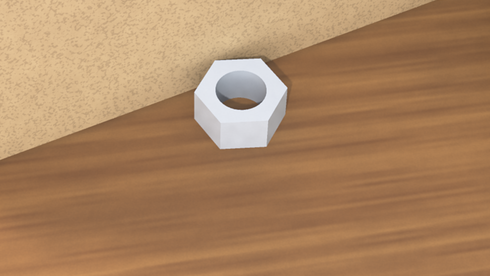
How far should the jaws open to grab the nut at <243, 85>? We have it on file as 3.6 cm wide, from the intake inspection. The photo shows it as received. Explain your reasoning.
Real size: about 3.6 cm, as given
Answer: 3.6 cm
